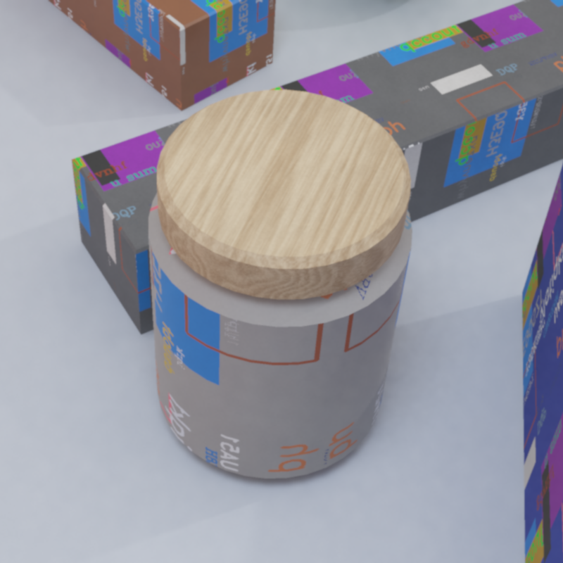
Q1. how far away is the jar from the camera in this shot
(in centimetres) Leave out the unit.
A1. 27.4

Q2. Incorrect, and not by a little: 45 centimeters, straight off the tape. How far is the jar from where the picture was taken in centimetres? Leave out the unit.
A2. 45

